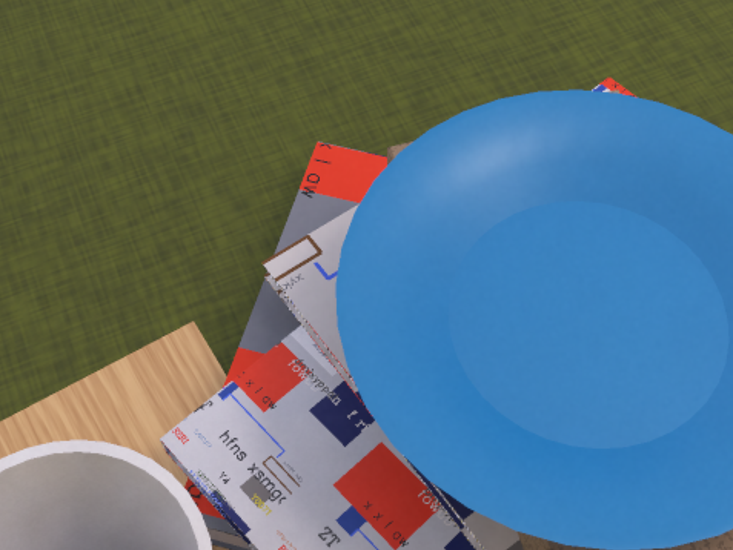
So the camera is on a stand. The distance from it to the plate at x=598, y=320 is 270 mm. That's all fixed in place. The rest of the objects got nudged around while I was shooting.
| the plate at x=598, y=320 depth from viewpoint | 270 mm |
